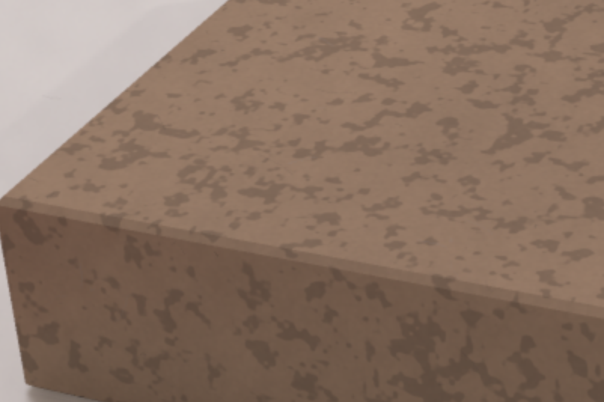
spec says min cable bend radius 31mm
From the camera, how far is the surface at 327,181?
223mm.

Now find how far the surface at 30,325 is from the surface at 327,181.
38mm.

